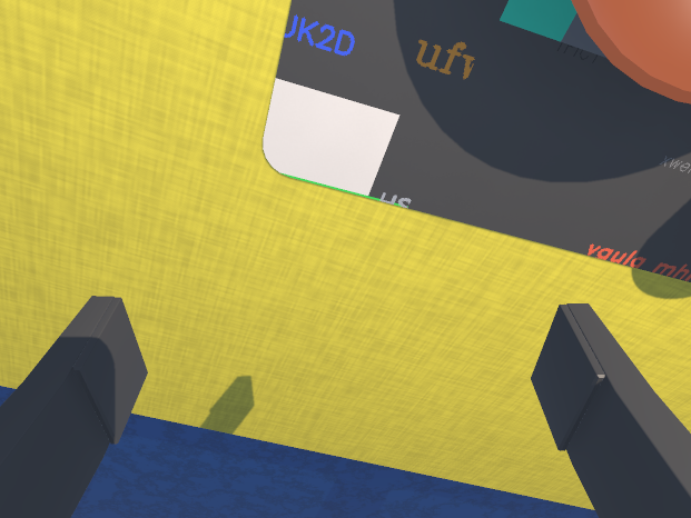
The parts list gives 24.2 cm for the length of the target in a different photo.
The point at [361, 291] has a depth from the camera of 21.9 cm.
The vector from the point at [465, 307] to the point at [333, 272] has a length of 6.6 cm.
